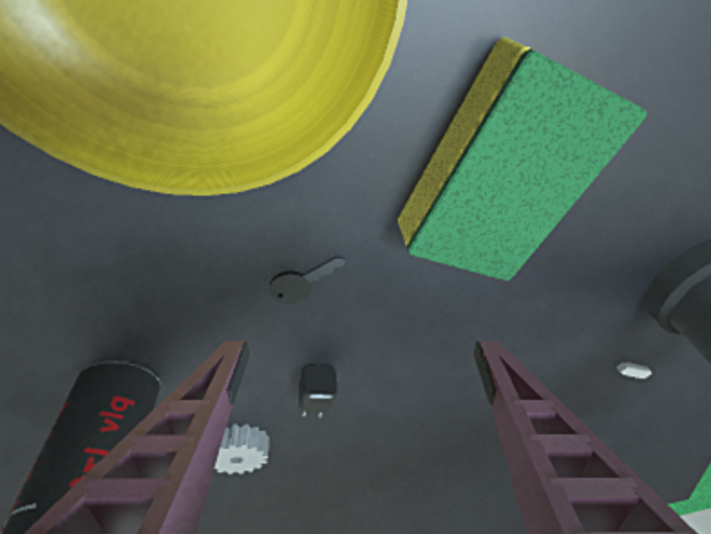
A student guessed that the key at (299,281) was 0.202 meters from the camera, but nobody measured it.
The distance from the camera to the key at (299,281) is 0.248 meters.
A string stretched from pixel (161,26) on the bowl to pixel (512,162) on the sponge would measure 0.157 meters.
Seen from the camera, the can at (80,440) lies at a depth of 0.235 meters.
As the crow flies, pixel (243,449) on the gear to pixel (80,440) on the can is 0.14 meters.
